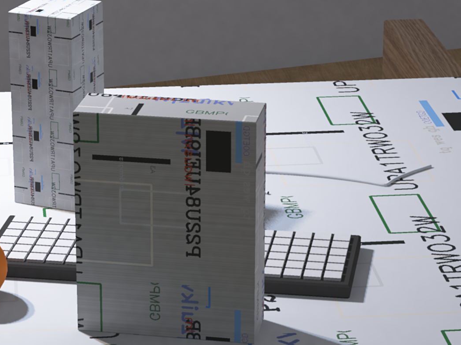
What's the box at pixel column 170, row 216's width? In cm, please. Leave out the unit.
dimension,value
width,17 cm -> 17
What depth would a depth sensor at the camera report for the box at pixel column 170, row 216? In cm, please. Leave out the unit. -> 177
